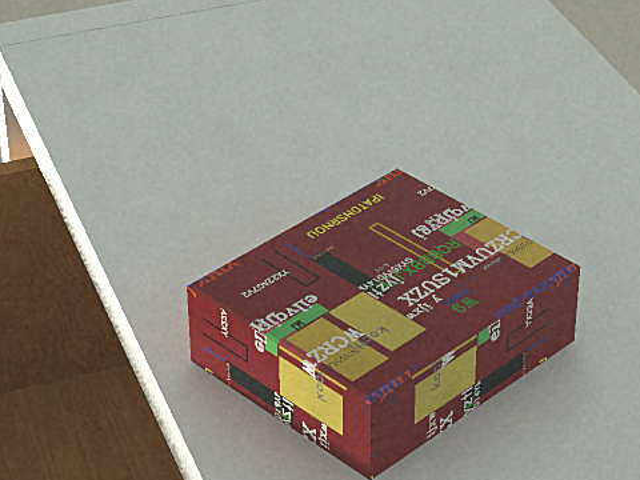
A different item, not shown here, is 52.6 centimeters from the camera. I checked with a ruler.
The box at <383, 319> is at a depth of 53.8 centimeters.
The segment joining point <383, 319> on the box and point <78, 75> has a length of 20.9 centimeters.
